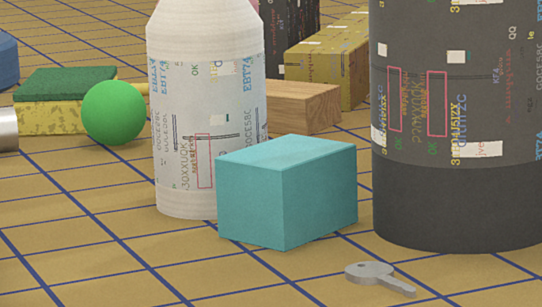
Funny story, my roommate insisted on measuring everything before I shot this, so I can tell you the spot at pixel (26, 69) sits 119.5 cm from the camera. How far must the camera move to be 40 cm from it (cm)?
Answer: 79.5
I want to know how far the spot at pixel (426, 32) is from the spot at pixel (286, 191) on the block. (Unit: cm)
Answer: 10.4
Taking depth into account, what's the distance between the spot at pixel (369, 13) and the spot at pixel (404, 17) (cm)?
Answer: 3.6
